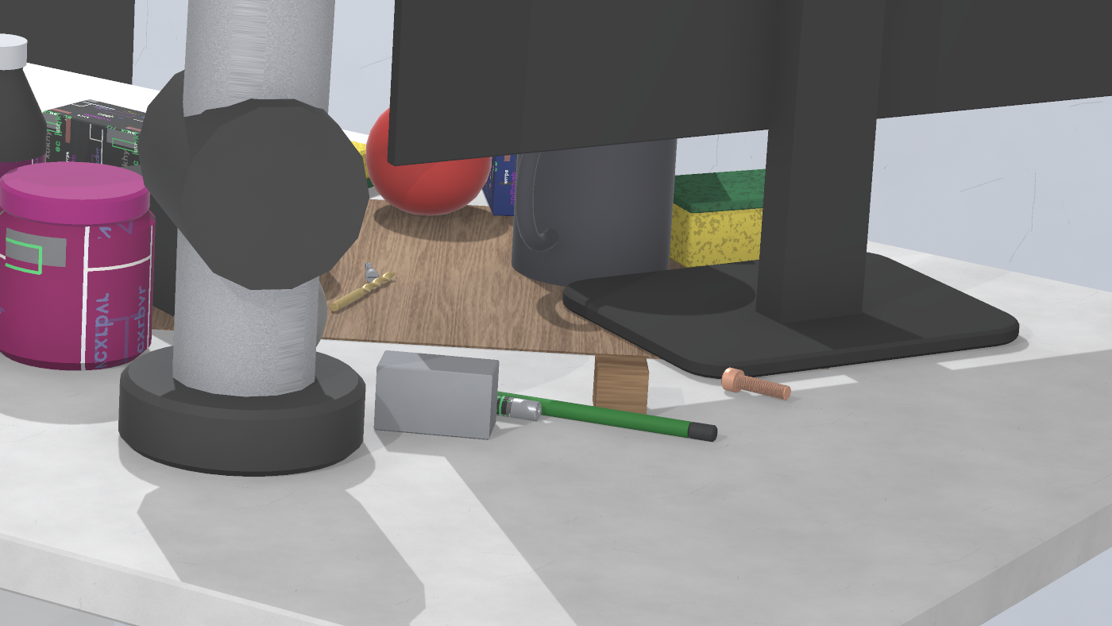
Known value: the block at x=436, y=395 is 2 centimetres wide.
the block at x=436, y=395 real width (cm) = 2
